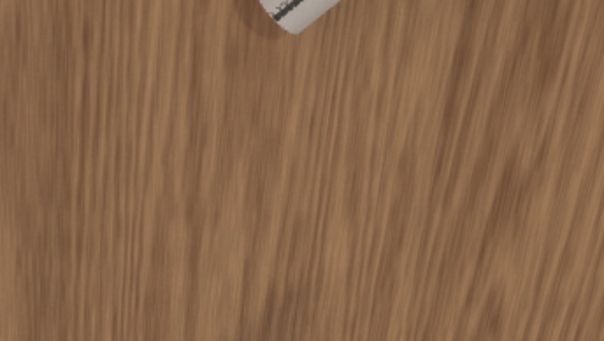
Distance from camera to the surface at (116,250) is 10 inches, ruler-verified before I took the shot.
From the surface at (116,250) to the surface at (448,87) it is 3 inches.
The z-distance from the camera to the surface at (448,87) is 9 inches.
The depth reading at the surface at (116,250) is 10 inches.
